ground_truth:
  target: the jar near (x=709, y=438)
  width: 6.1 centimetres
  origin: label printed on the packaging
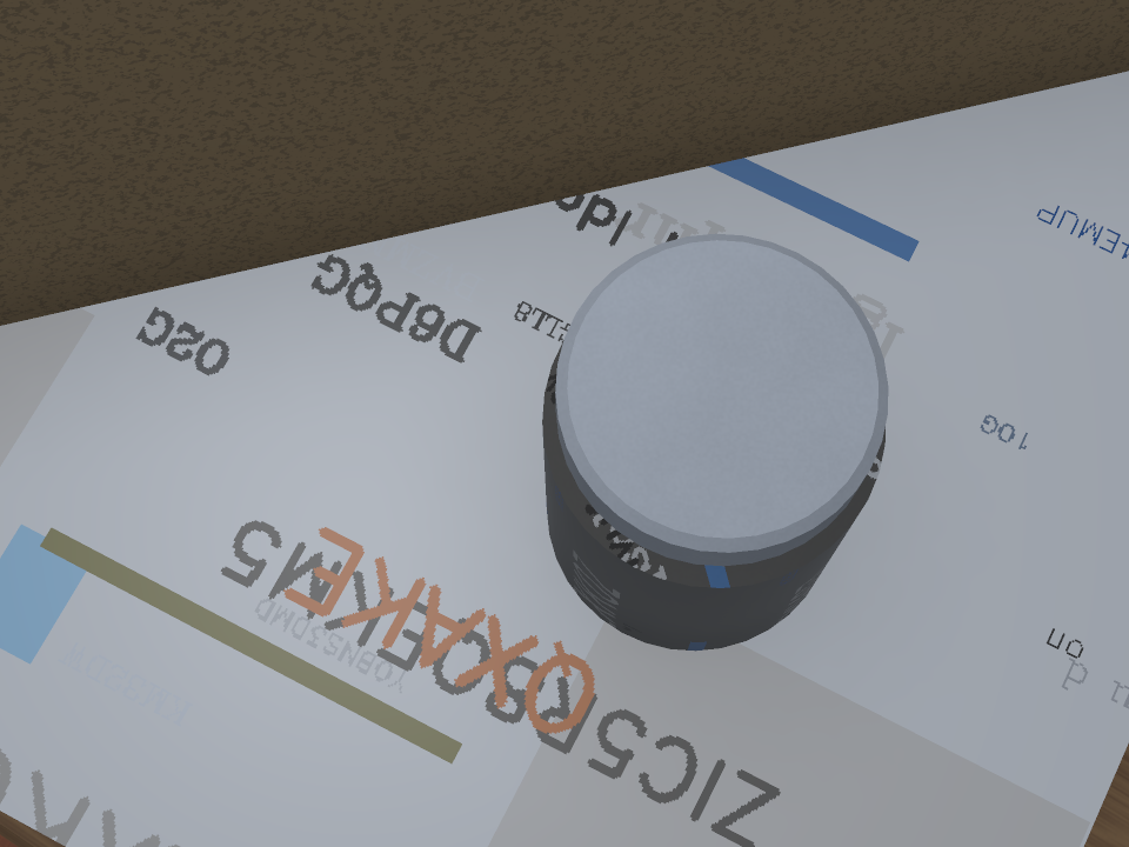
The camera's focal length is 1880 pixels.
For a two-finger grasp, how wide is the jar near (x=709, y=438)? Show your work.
True size = 6.1 cm (your figure)
No estimate is needed, so the answer is 6.1 cm.
